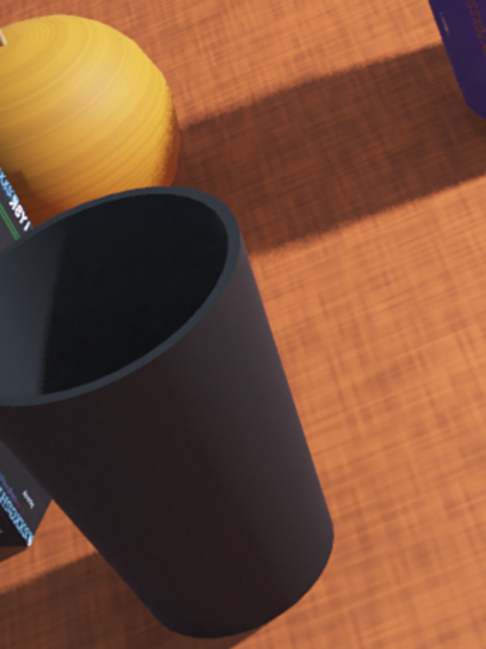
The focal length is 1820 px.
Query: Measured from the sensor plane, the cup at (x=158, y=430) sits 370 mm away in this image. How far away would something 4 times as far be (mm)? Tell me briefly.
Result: That comes to 1480 mm.
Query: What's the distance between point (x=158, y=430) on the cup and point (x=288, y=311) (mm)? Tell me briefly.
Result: I get 140 mm.
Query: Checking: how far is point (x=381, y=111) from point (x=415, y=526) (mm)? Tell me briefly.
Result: It comes to 182 mm.
